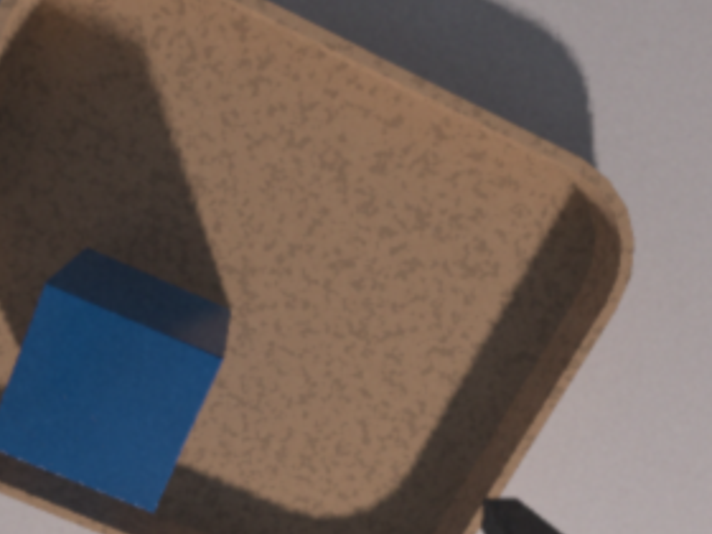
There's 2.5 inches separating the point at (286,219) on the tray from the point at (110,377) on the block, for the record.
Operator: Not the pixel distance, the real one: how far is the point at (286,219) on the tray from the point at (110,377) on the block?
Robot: 2.5 inches
